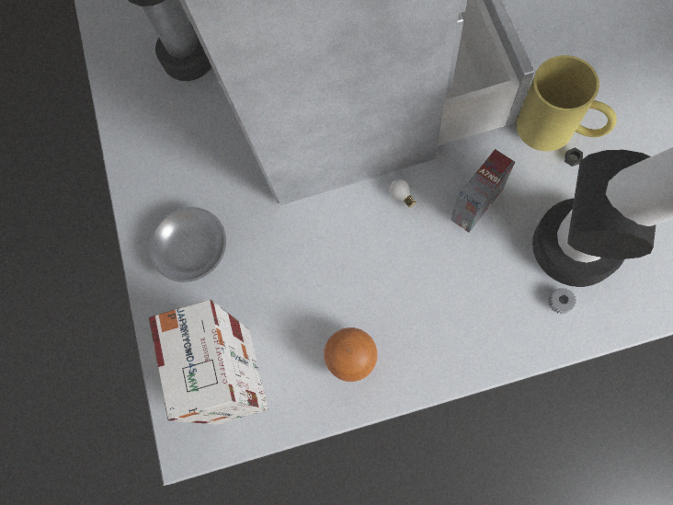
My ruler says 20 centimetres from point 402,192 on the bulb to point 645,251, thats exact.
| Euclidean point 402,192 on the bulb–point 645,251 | 20 centimetres |
